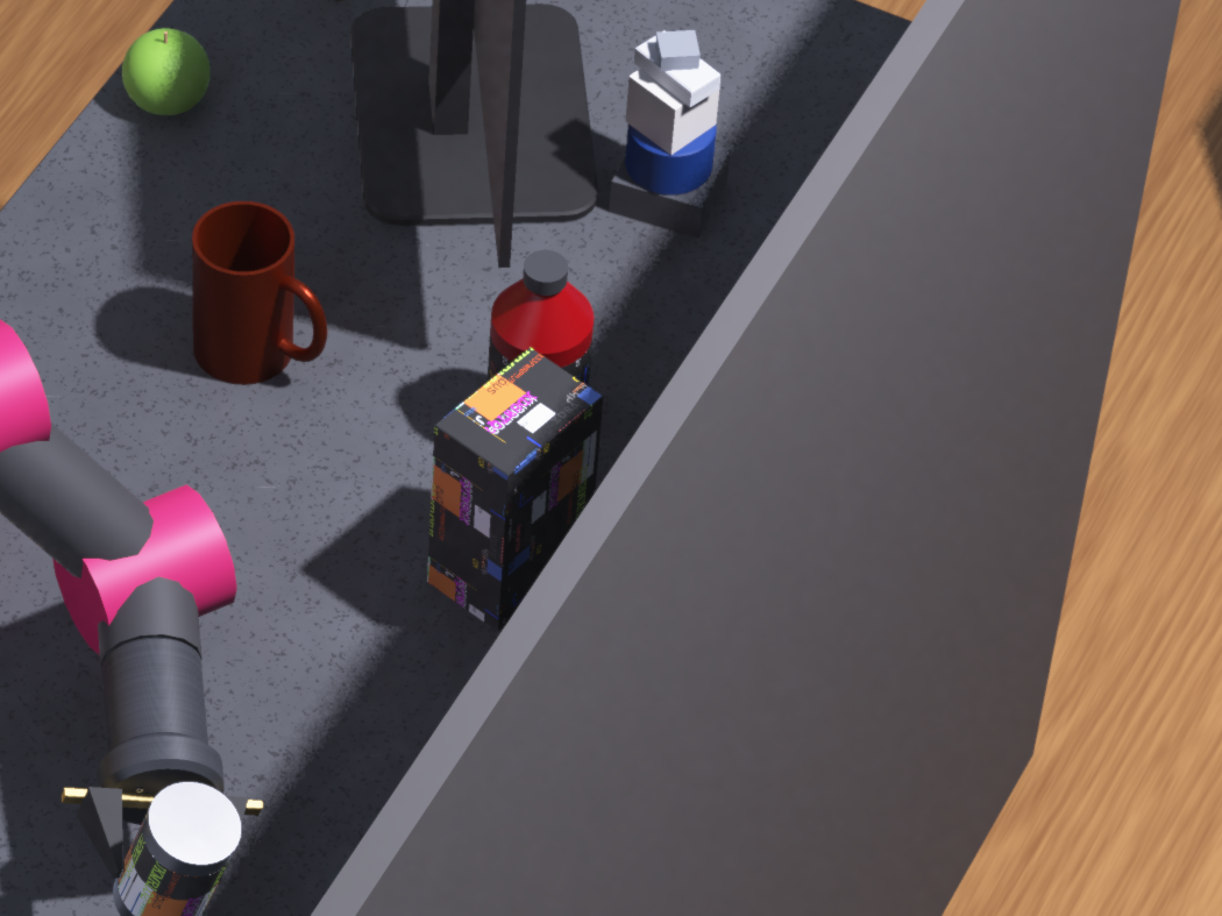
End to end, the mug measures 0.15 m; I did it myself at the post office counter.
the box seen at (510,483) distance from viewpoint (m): 3.86
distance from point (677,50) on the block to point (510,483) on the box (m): 0.5
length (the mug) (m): 0.15
